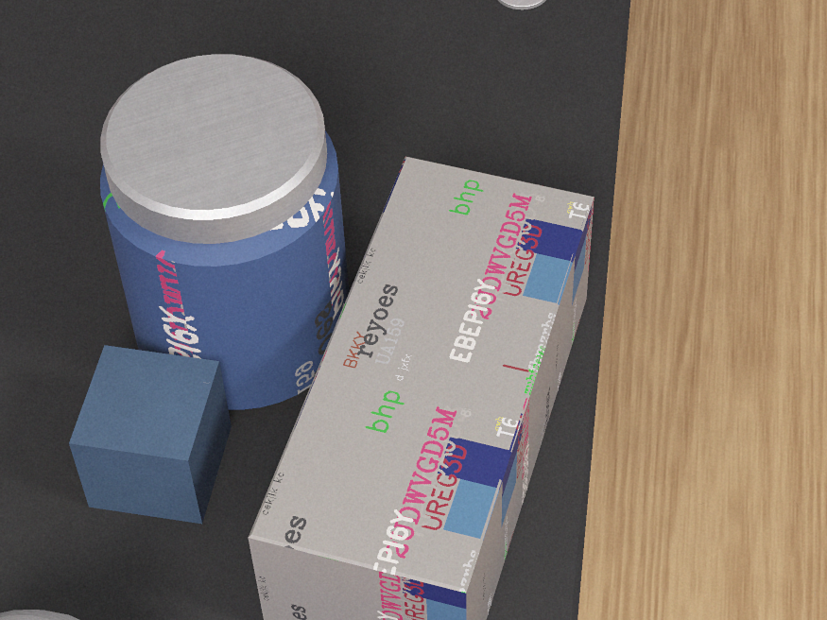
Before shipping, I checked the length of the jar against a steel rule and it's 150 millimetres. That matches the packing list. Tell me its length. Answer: 150 millimetres end to end.
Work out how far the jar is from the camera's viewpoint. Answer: That's 699 millimetres.
